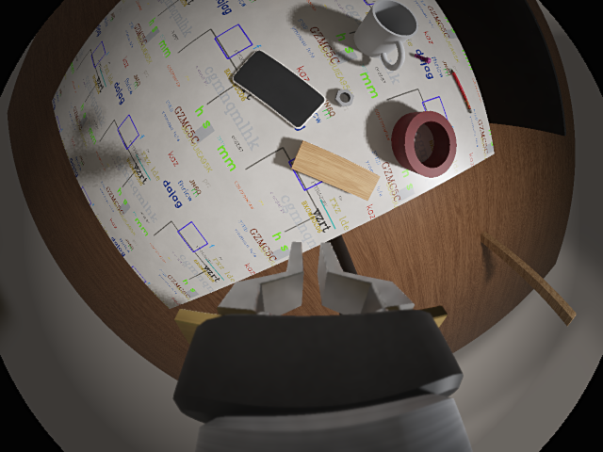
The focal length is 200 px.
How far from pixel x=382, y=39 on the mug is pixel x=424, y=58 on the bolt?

0.124 m

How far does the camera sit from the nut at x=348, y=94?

0.26 m

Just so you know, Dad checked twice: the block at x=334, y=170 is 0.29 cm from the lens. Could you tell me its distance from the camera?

About 0.293 m, going by the photo. Is 0.29 cm a typo?

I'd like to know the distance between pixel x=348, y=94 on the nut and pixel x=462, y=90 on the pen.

0.244 m

